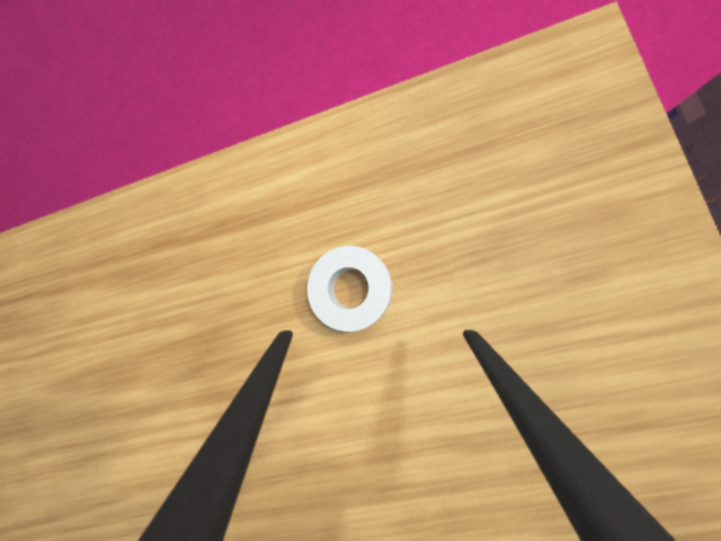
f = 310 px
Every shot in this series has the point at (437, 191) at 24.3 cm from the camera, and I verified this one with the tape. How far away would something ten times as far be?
243 cm
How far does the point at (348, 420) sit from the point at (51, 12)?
About 224.7 cm
